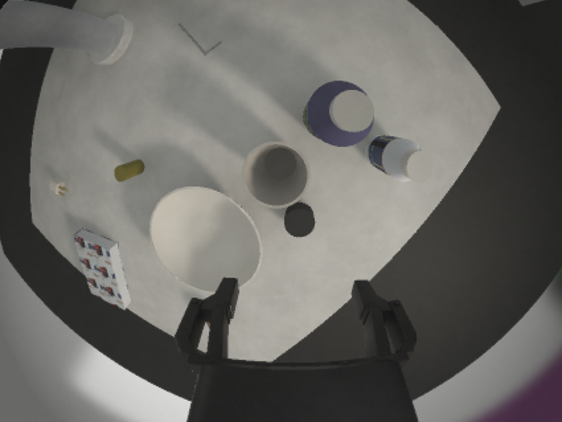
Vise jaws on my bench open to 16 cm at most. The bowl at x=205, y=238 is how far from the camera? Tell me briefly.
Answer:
Close to 33 cm.
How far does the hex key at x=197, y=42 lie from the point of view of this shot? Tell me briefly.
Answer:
It's roughly 22.4 cm from the lens.
